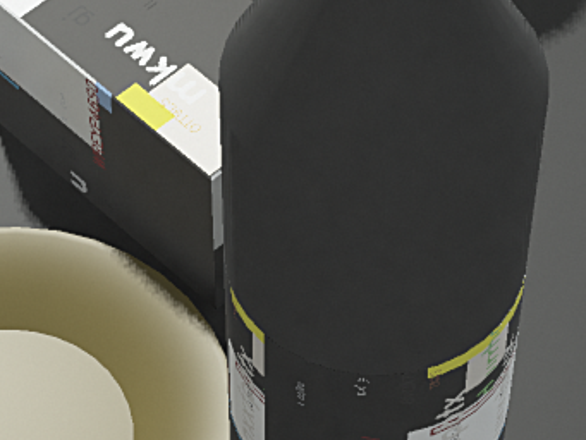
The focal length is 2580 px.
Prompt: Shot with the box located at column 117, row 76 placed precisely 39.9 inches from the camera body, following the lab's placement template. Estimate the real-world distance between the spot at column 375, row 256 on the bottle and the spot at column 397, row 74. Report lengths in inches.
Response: ~2.5 inches.

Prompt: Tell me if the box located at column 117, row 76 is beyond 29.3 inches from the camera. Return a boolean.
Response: True

